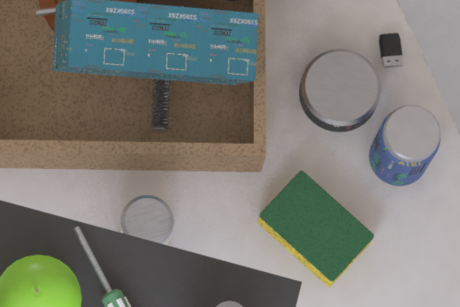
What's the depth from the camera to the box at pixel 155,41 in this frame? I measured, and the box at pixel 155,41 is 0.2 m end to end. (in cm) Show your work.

Physical size = 20.0 cm, as given
Opposite edges: (54, 33), (256, 49)
Size in the image = sqrt((256 - 54)**2 + (49 - 33)**2) = 203 px
Focal length ~ 2160 px
Distance from the camera = focal length * physical size / size in the image = 2160 * 20.0 / 203 = 212.8 cm
